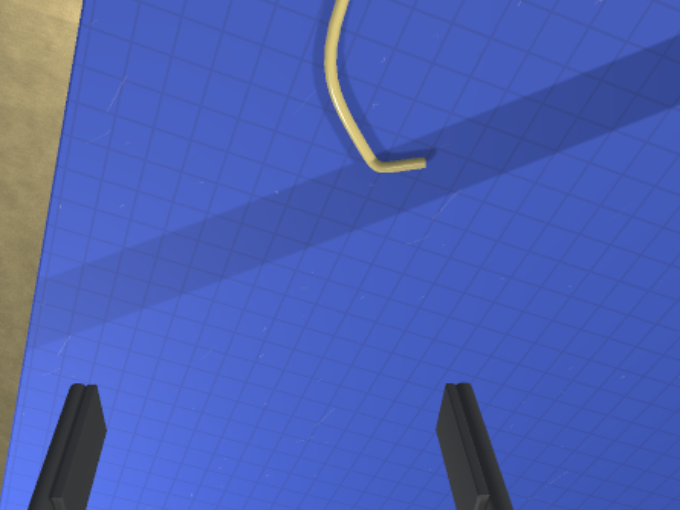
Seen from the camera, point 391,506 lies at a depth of 61.2 cm.
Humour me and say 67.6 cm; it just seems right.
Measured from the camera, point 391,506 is 61.2 cm away.
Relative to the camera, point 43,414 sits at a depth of 53.2 cm.
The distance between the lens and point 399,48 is 36.7 cm.
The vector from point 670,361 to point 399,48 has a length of 32.7 cm.
